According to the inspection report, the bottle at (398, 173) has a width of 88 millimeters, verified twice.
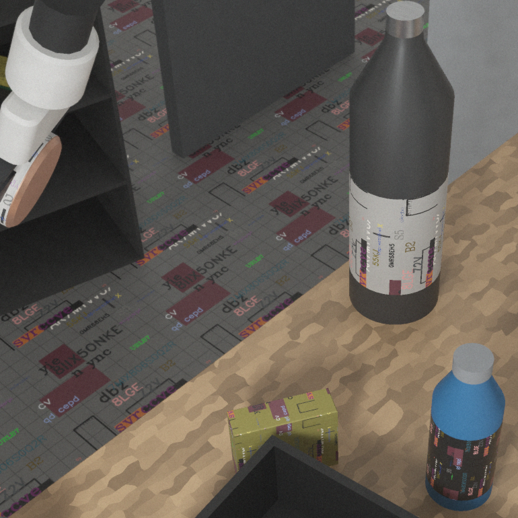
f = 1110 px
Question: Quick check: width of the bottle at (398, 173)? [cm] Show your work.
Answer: Real span = 8.8 cm (as stated)
Answer: 8.8 cm
